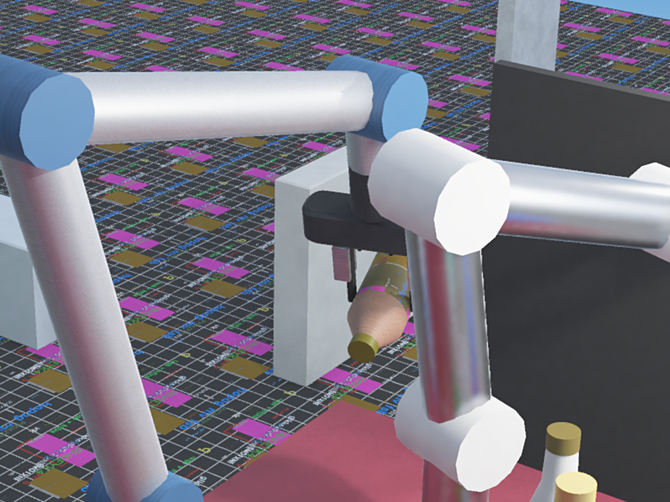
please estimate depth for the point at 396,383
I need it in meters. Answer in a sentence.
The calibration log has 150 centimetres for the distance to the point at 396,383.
It's 1.5 metres away.
